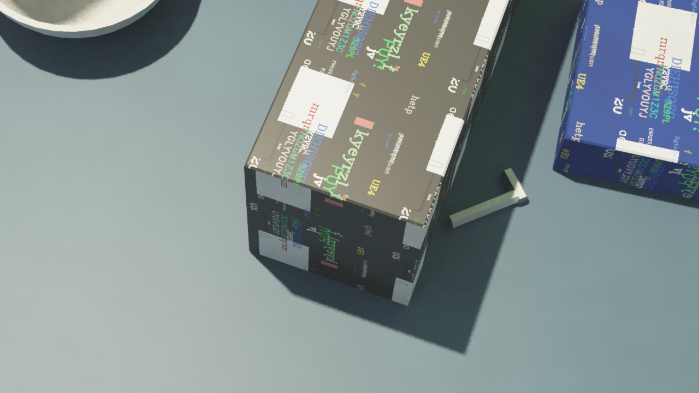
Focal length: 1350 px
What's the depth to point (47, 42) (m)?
0.6 m.

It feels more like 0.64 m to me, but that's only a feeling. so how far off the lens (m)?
0.6 m.

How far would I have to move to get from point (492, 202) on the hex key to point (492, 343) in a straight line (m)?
0.06 m.

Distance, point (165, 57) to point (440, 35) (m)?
0.14 m.

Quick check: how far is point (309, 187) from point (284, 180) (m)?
0.01 m.

